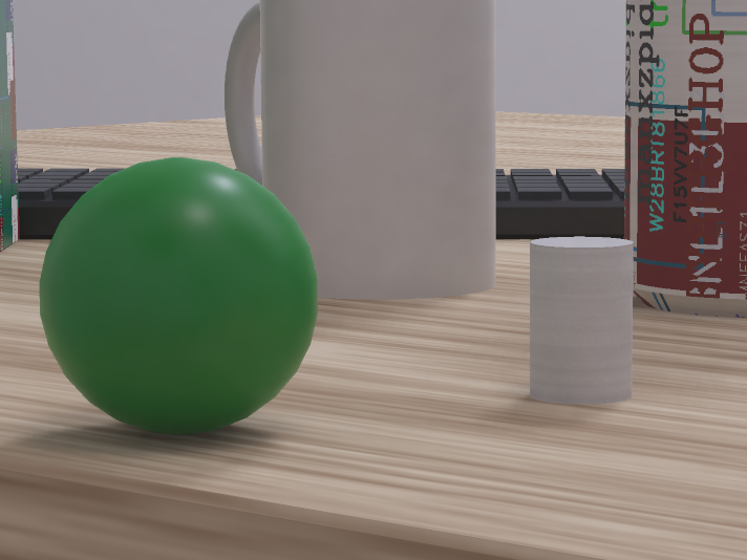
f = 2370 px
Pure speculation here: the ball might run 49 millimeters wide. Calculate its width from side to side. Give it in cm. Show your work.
Distance ≈ 47.8 cm
Edge pixels: (40, 295), (317, 295)
Span in the image = 317 - 40 = 277 px
Physical span = distance · span in the image / focal length = 47.8 · 277 / 2370 = 5.6 cm
